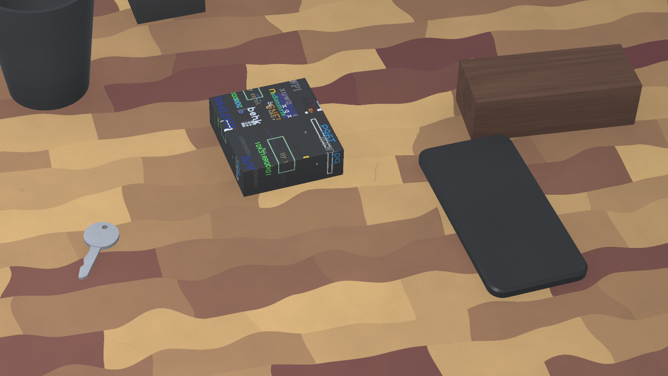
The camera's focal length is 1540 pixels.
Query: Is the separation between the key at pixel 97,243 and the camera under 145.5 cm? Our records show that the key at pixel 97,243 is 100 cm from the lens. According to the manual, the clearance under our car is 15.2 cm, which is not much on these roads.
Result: yes
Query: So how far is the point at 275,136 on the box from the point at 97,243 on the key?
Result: roughly 14.2 cm
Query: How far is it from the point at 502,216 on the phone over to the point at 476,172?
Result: roughly 4.5 cm
